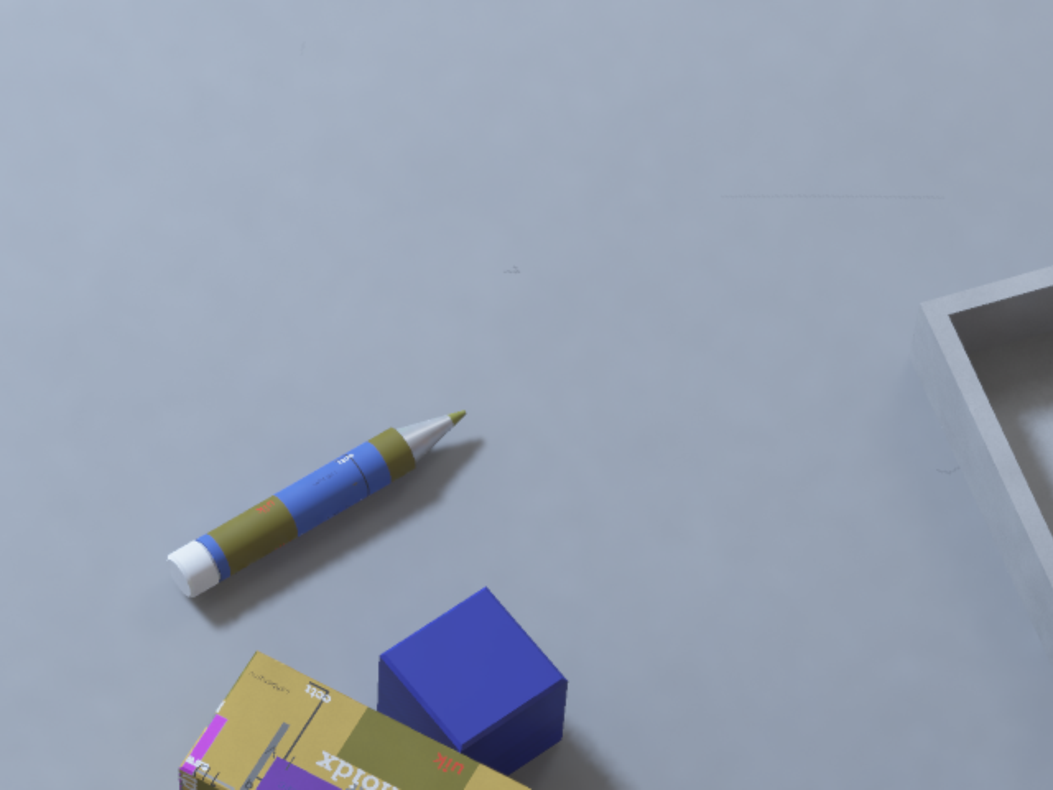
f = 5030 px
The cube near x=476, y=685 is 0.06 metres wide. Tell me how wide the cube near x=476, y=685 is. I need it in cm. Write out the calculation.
Actual span ≈ 6.0 cm (given)
There's nothing to calculate: the width is 6.0 cm.
